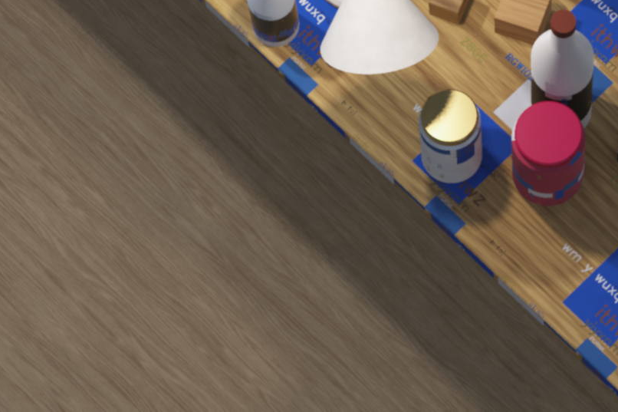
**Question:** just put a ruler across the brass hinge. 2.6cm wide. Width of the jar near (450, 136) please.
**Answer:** About 7cm

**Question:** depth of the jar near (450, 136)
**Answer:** About 429cm

